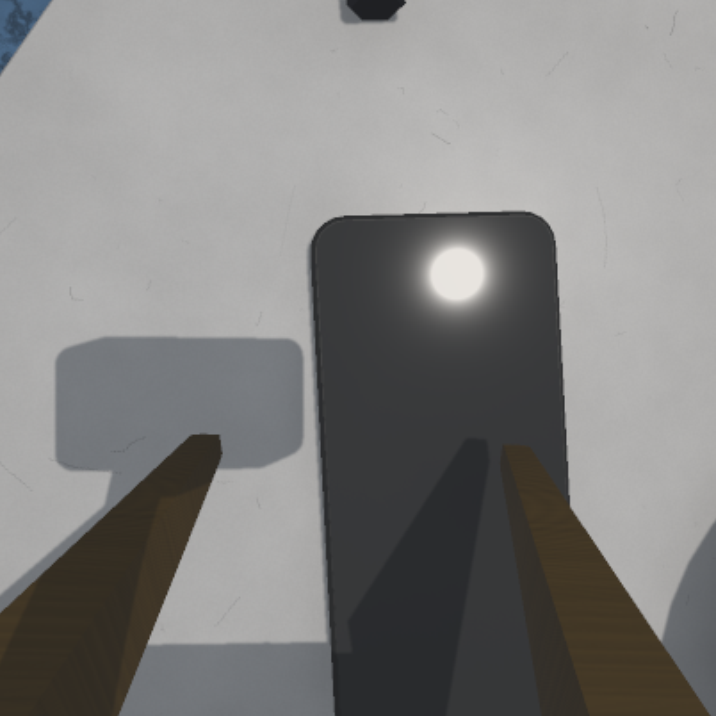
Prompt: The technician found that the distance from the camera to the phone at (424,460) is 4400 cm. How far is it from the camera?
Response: That 4400 cm doesn't fit this picture. I'd estimate 16 cm.

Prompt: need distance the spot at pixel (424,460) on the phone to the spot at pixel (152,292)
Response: 10 cm

